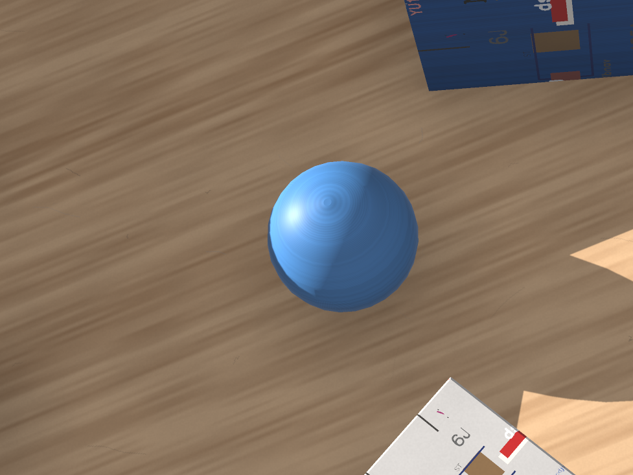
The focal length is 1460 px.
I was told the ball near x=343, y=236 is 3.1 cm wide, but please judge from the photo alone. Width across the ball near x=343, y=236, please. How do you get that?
Distance from the camera ≈ 53.8 cm
Edges: (267, 236), (418, 236)
Size in the image = 418 - 267 = 151 px
Actual size = distance from the camera * size in the image / focal length = 53.8 * 151 / 1460 = 5.6 cm
